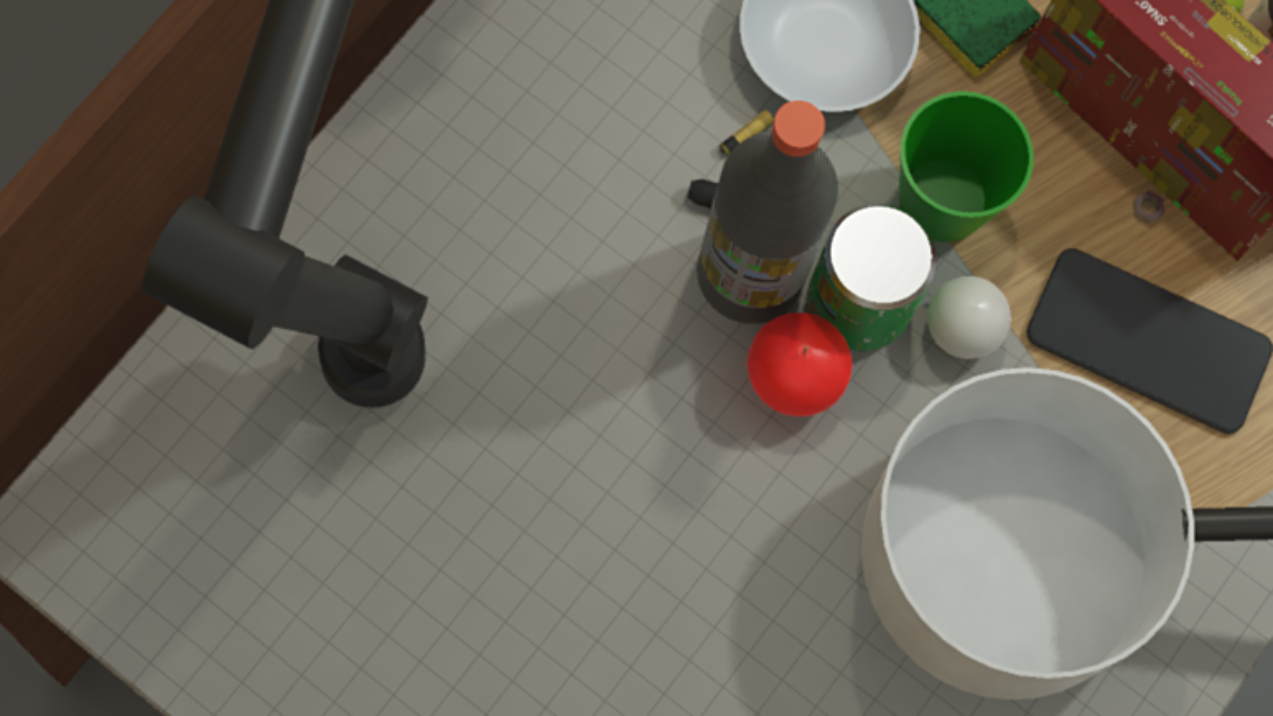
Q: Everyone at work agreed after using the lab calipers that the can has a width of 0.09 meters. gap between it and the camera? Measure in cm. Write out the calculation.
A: True size = 9.0 cm (given)
Edge pixels: (823, 250), (919, 302)
Apparent size = √((919 − 823)² + (302 − 250)²) = 109 px
Focal length ≈ 2670 px
Distance from the camera = focal length × true size / apparent size = 2670 × 9.0 / 109 = 220.5 cm
